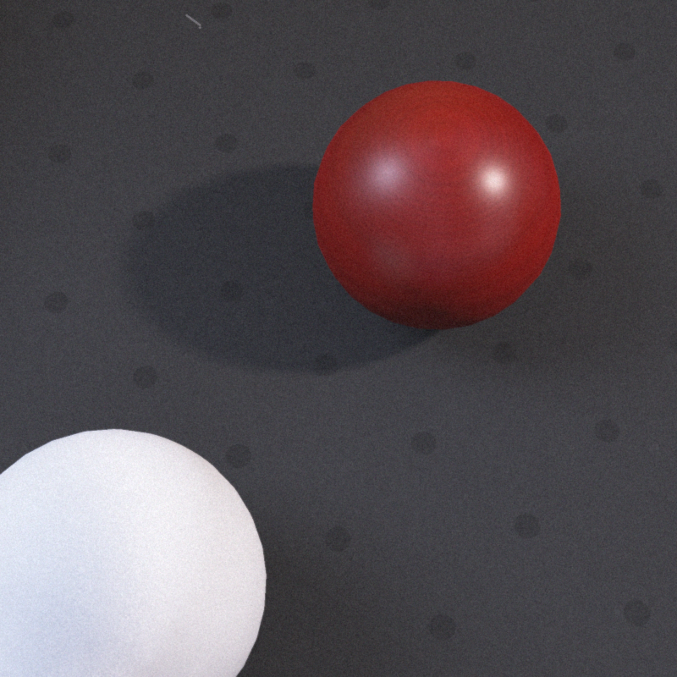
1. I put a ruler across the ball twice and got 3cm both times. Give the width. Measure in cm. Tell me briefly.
3 centimeters wide.
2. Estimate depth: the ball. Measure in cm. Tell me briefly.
It's 15.4 centimeters away.
